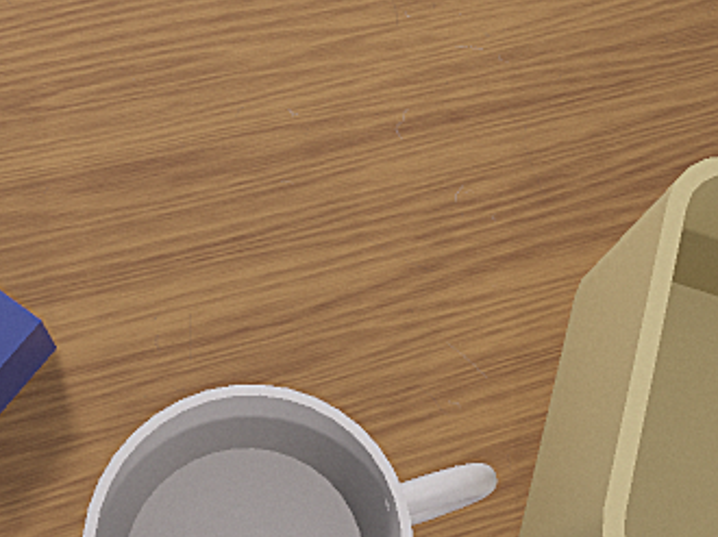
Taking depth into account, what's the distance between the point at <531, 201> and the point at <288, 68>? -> About 11.2 centimeters, straight-line.
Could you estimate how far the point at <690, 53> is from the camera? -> Around 44.9 centimeters.
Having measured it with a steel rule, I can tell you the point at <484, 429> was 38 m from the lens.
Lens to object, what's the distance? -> I think there's been a mix-up: it looks like 37.9 centimeters, not 38 m.
